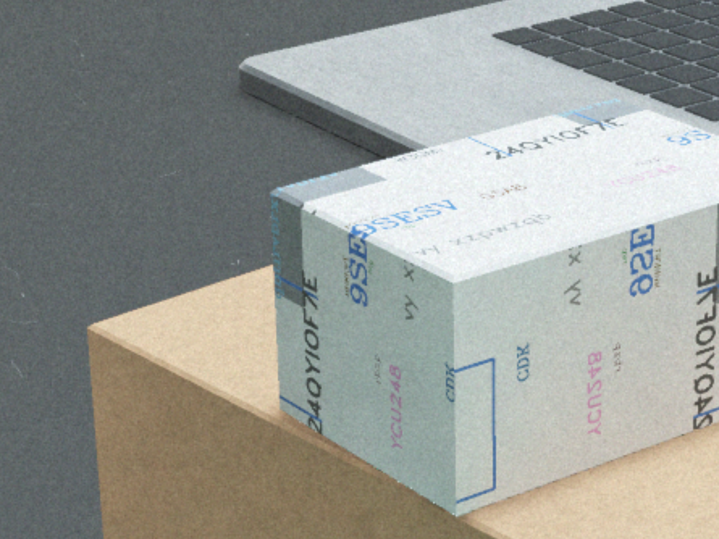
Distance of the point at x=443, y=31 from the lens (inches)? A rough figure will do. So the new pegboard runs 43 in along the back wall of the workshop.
39
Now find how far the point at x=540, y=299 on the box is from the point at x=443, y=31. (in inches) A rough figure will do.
24
